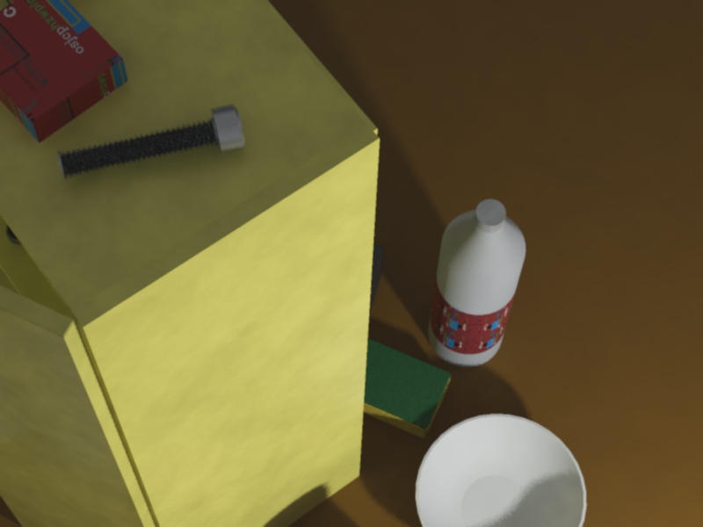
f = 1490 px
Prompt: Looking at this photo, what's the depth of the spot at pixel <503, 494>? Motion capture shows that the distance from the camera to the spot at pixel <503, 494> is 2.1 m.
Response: 2.1 m

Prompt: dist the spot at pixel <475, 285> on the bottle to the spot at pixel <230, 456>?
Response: 0.43 m

